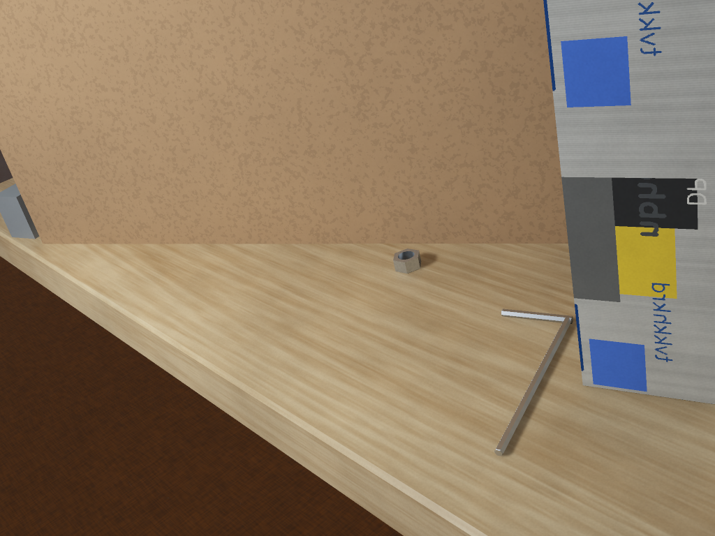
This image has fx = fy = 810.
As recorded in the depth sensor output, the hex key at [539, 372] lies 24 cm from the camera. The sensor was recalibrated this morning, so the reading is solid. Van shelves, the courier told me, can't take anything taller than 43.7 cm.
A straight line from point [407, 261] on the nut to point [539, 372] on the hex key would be 8.6 cm long.
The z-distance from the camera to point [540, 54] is 27.4 cm.
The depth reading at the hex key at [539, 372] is 24 cm.
